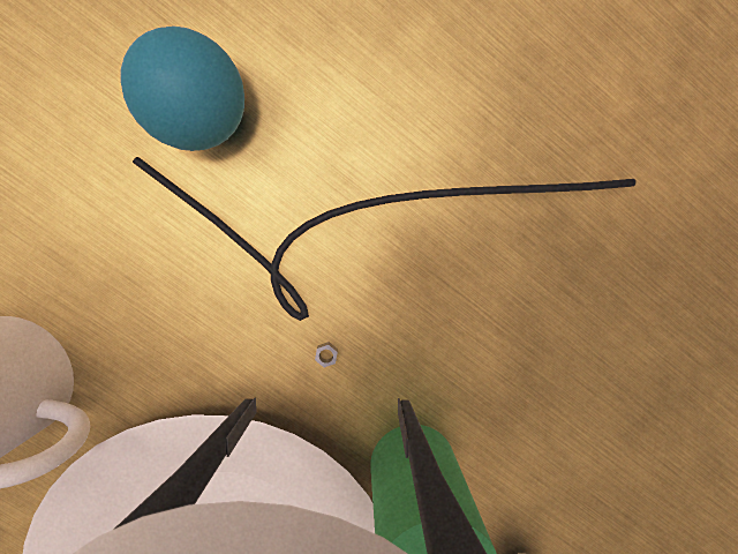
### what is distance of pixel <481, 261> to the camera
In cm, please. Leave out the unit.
25

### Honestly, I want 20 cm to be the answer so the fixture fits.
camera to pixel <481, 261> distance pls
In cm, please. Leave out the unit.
25

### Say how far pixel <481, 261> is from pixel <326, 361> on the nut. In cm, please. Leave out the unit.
11.5

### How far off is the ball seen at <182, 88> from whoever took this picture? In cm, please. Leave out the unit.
17.9

